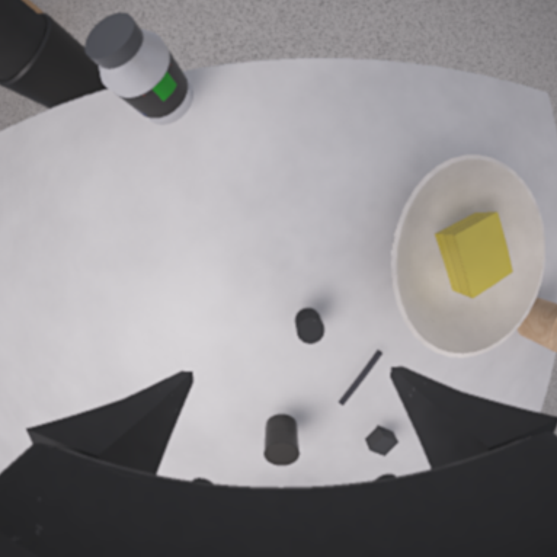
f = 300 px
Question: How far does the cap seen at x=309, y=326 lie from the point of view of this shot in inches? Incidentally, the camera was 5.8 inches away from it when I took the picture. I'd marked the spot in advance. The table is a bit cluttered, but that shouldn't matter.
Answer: 5.8 inches.

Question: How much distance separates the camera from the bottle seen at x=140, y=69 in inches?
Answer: It's 3.6 inches away.

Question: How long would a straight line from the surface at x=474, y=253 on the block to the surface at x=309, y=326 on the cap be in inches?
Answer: It comes to 3.7 inches.

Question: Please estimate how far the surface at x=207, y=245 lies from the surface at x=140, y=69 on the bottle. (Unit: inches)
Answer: It comes to 3.8 inches.

